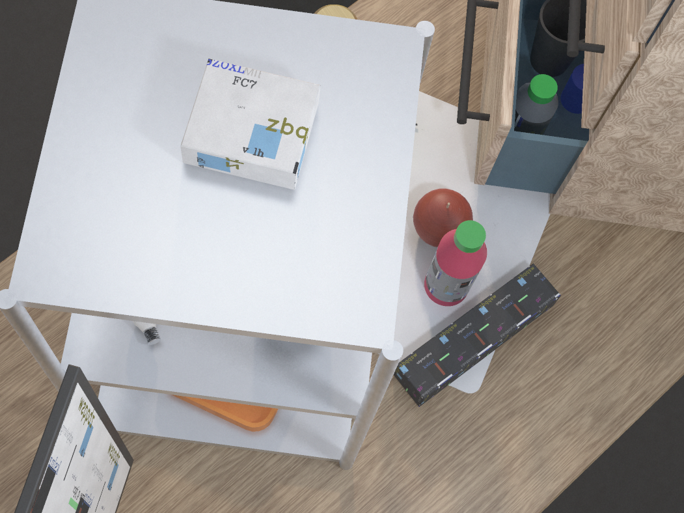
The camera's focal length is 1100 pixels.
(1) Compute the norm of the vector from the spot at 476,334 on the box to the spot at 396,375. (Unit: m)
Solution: 0.096
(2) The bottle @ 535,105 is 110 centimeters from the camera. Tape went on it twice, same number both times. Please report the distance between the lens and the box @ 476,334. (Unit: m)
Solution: 1.067
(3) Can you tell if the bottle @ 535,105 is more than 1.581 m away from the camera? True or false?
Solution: false
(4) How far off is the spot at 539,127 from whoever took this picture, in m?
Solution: 1.128
